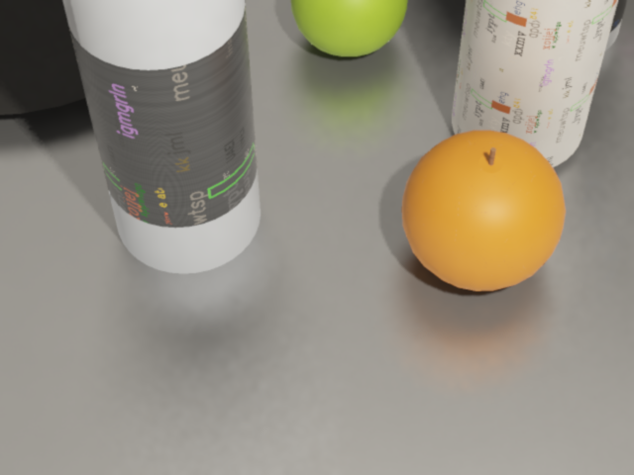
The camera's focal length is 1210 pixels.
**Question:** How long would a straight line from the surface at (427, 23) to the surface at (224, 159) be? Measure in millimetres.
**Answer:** 216 mm

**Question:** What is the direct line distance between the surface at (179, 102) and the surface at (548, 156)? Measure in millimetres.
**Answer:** 220 mm

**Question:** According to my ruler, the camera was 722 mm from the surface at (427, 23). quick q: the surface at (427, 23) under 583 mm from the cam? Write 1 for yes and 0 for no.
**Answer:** 0

